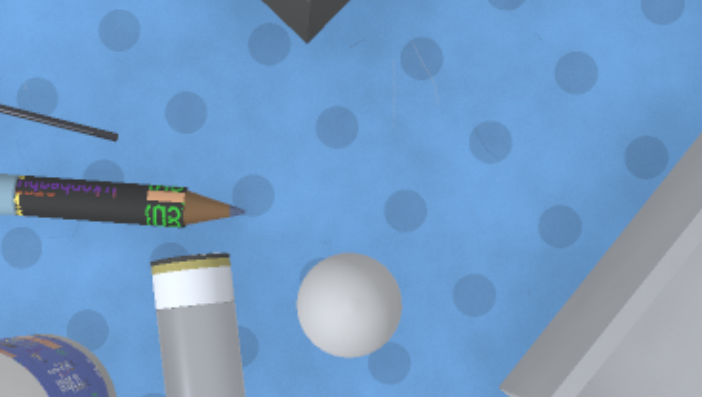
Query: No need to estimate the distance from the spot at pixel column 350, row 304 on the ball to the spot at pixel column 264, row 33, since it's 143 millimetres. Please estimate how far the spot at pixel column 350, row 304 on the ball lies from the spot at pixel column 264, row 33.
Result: 143 millimetres
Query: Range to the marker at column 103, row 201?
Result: 414 millimetres
